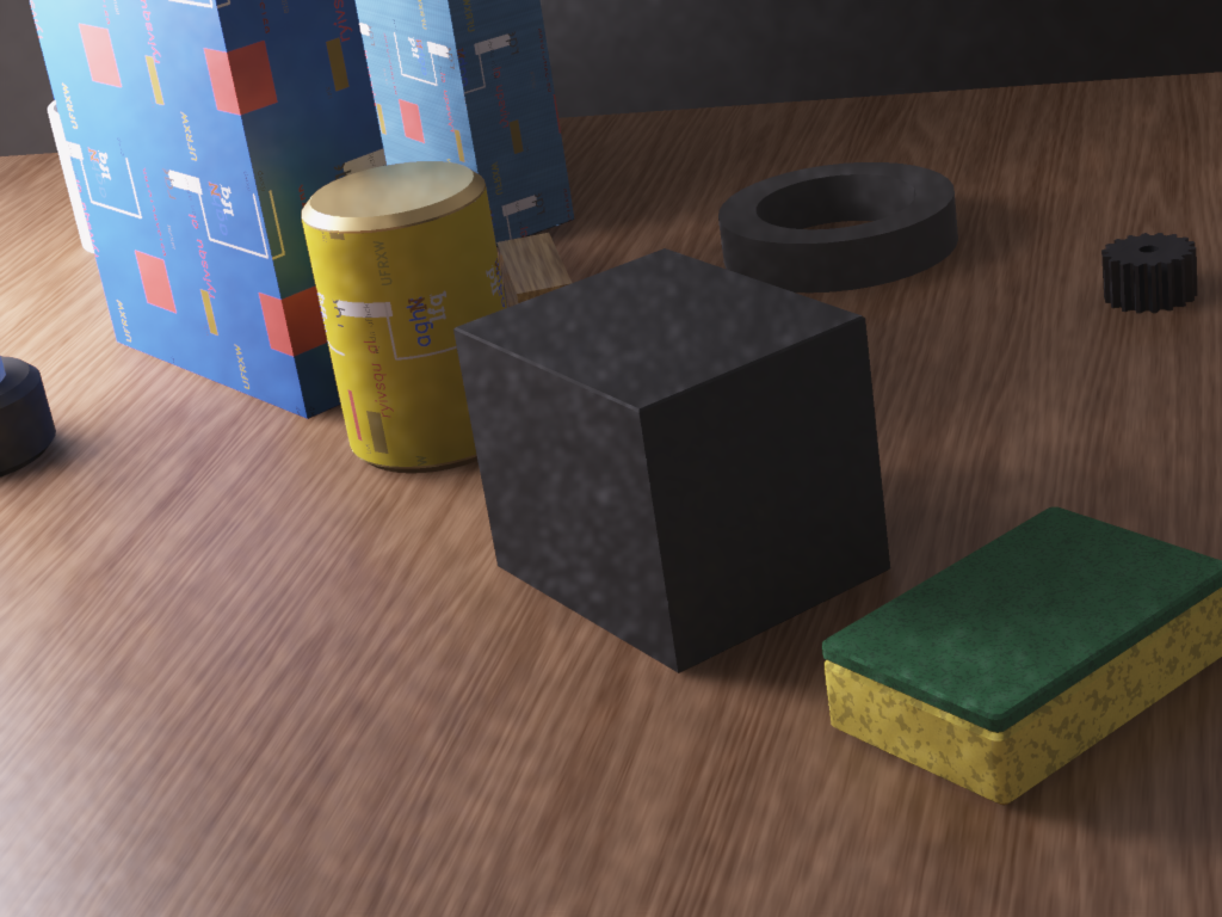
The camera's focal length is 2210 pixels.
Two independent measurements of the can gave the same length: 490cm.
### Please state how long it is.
It looks closer to 12.5cm, so I'd double-check that 490cm.

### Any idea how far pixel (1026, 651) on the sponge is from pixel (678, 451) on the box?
Roughly 12.6cm.

